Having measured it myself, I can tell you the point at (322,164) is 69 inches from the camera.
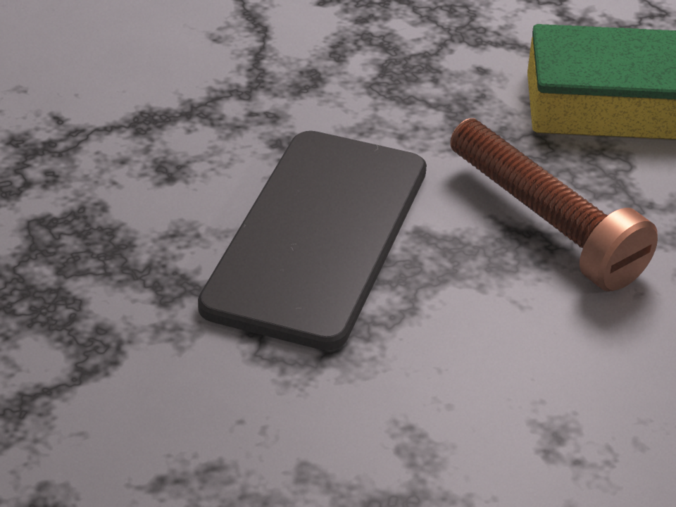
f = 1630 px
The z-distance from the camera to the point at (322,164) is 69 inches.
